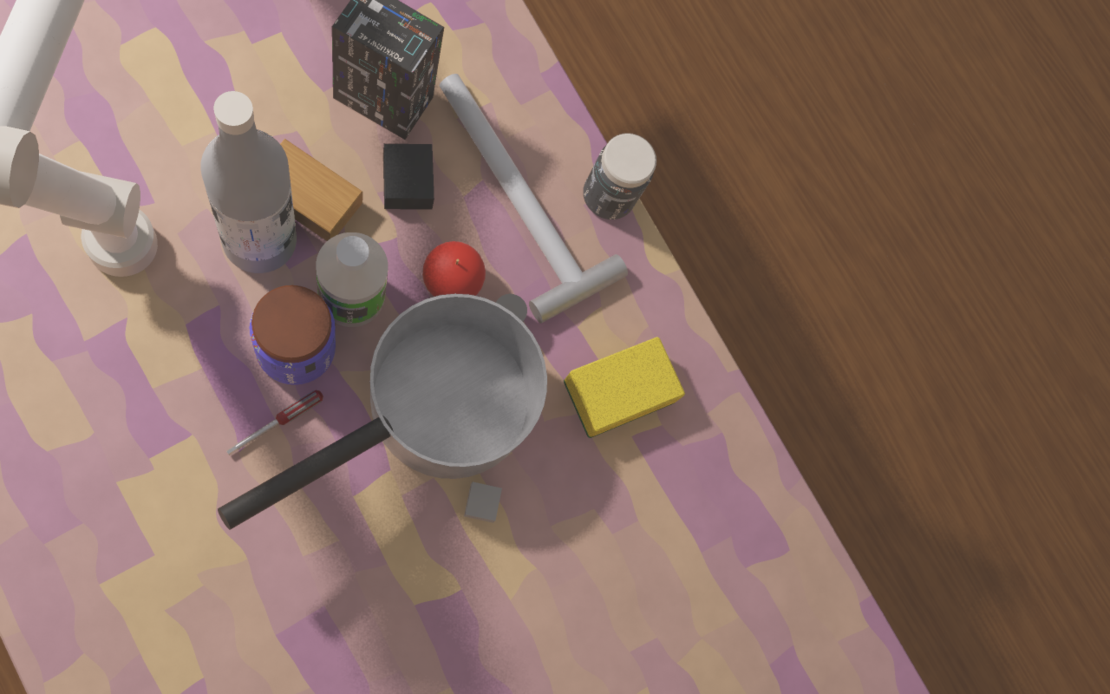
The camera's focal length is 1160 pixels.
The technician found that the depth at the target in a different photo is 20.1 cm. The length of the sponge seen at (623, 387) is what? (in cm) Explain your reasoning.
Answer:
Distance from the camera ≈ 119.7 cm
Opposite edges: (574, 407), (672, 366)
Apparent size = sqrt((672 - 574)^2 + (407 - 366)^2) = 106 px
True size = distance from the camera * apparent size / focal length = 119.7 * 106 / 1160 = 10.9 cm
